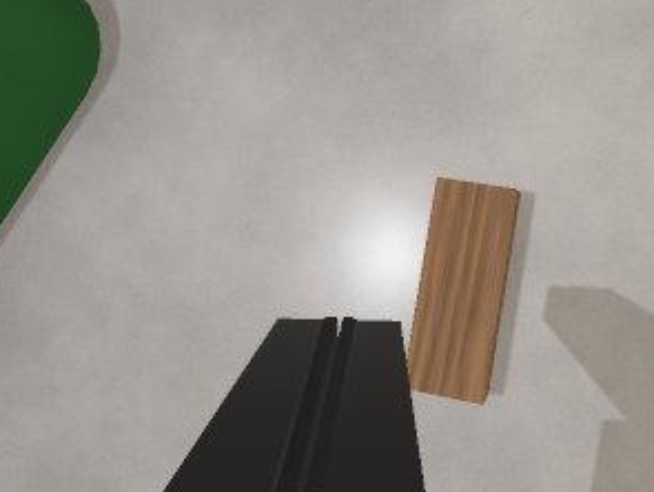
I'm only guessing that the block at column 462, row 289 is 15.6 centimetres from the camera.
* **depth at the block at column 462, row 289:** 21.7 centimetres
